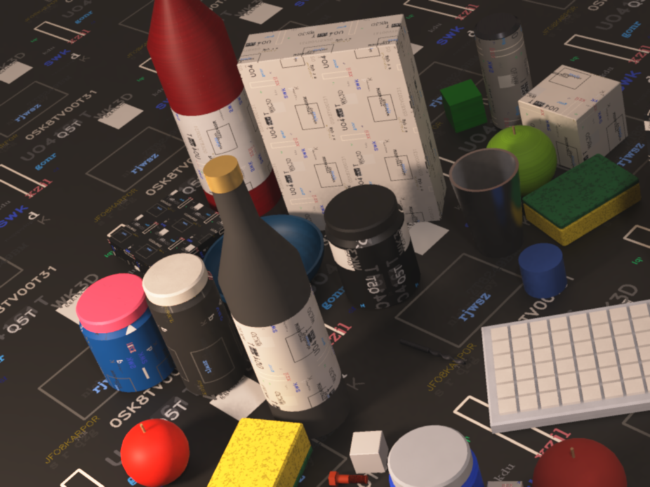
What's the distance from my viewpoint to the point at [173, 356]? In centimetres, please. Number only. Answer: 129.3
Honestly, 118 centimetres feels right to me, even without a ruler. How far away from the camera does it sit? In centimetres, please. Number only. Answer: 129.3
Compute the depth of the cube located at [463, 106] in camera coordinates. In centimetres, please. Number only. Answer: 153.7
